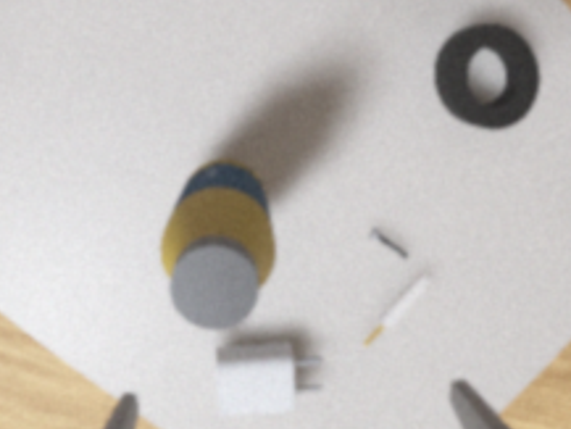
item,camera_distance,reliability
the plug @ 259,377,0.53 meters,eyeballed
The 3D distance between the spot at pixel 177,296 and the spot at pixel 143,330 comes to 0.16 meters.
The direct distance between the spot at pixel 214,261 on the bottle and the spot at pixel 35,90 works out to 0.18 meters.
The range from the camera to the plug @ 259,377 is 0.32 meters.
